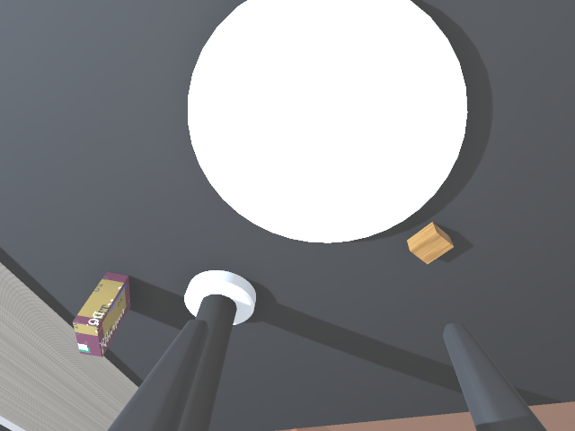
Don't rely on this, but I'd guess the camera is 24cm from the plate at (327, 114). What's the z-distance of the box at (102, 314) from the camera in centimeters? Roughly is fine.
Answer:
42
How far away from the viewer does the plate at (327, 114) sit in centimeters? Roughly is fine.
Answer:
31
